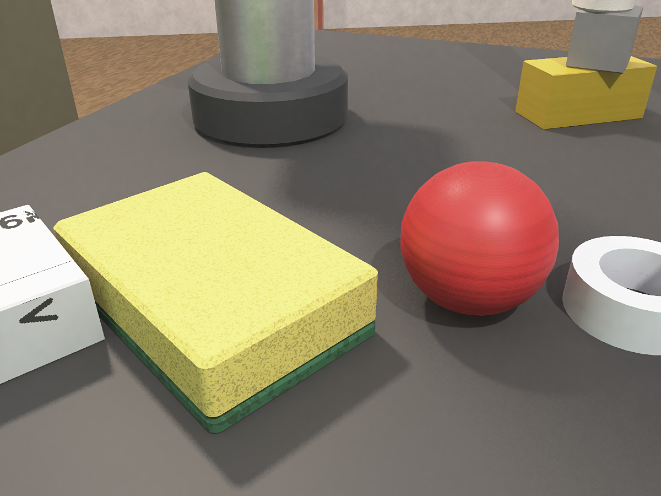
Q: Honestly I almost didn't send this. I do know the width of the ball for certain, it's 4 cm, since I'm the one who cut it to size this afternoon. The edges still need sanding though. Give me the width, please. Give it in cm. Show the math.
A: Real size = 4.0 cm (your figure)
No estimate is needed, so the answer is 4.0 cm.
